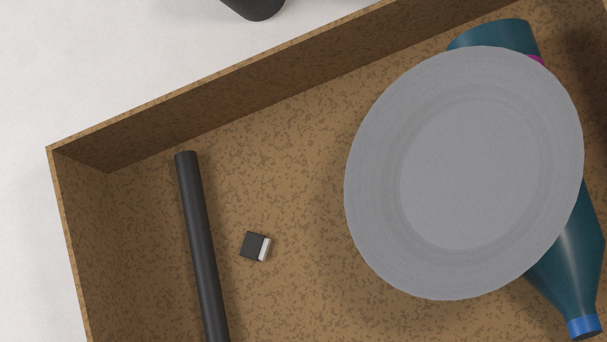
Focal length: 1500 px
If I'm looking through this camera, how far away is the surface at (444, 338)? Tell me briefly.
About 1.48 meters from the camera.
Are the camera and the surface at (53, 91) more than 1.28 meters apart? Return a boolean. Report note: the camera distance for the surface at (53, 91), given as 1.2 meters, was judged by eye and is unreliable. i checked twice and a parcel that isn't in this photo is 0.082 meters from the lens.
true
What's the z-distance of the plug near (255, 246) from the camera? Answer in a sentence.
The camera is 1.58 meters from the plug near (255, 246).
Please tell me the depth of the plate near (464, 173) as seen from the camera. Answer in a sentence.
That's 1.42 meters.
